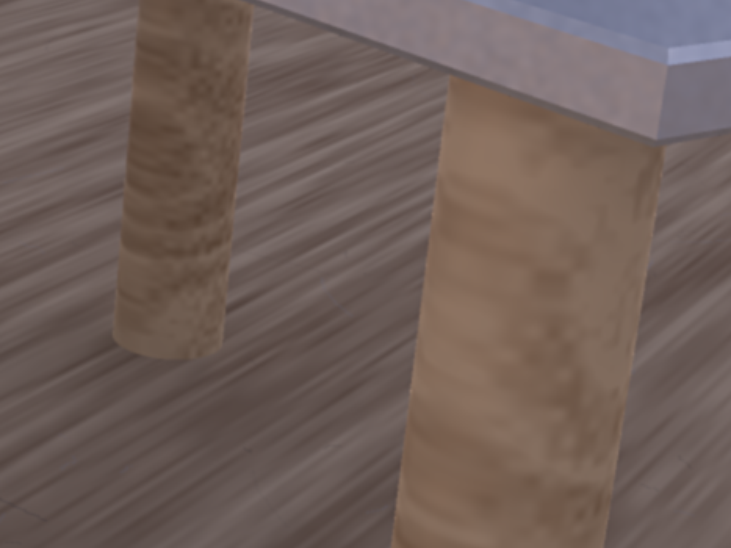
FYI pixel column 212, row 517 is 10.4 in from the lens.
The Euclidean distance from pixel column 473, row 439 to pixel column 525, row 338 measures 0.3 in.
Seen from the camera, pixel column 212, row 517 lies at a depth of 10.4 in.
